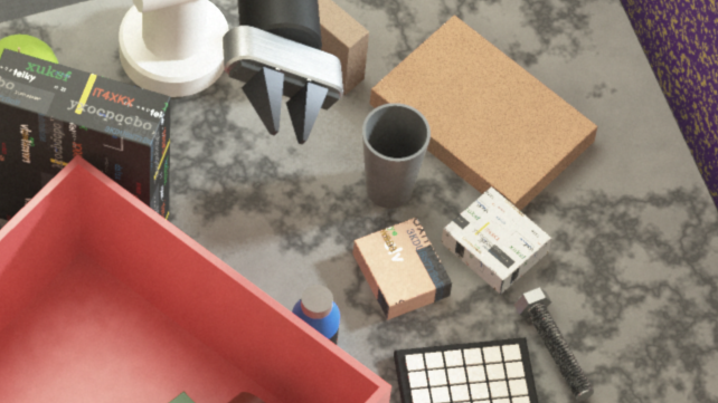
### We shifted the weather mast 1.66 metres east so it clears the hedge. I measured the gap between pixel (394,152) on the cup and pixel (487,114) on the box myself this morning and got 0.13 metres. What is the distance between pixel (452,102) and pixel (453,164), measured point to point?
0.08 metres

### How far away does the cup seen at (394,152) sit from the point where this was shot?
4.03 metres

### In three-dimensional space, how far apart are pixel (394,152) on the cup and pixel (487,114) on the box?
0.13 metres

